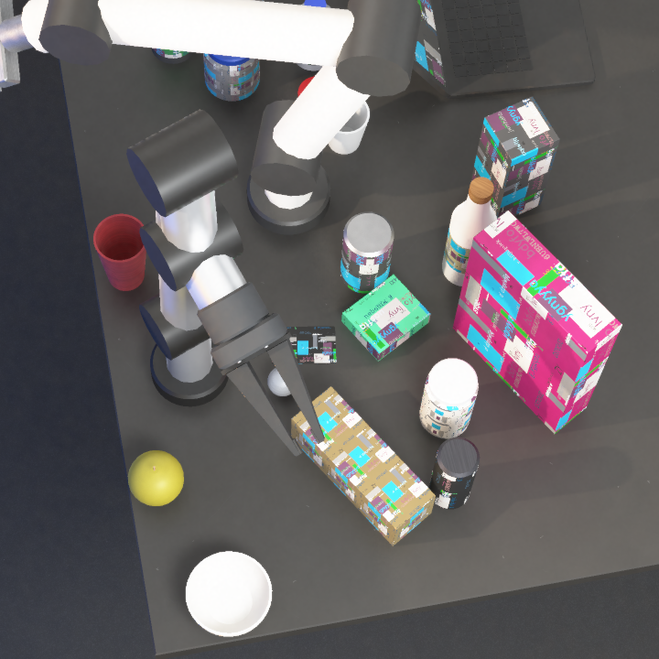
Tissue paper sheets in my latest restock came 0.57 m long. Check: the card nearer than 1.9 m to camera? No.
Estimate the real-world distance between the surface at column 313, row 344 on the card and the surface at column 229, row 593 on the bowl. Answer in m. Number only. 0.36
